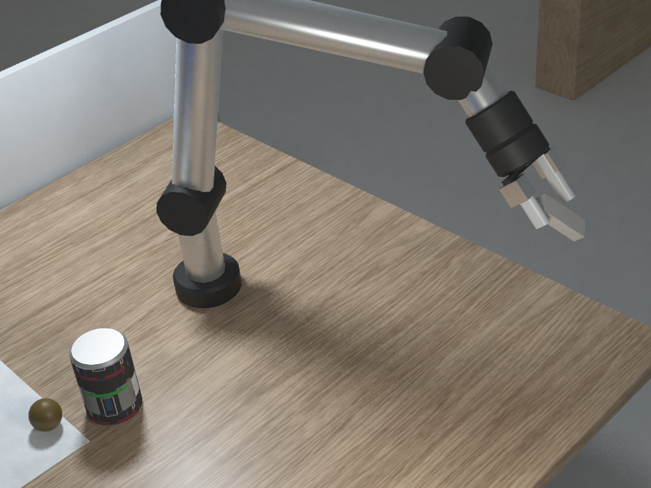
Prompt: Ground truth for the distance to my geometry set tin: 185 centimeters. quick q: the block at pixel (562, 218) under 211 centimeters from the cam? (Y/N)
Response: Y

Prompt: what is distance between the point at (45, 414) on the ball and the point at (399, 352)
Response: 47 centimeters

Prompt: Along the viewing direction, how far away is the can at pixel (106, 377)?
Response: 132 centimeters

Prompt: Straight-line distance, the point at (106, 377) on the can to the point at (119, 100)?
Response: 73 centimeters

